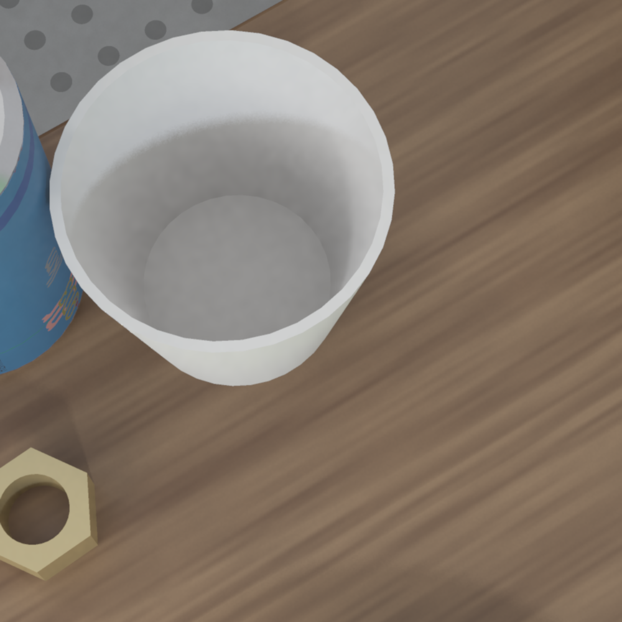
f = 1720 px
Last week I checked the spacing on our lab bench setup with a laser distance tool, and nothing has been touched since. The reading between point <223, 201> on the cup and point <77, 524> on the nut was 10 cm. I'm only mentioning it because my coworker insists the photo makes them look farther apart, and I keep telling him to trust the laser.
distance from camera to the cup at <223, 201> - 47.8 cm
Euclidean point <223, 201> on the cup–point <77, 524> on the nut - 10 cm
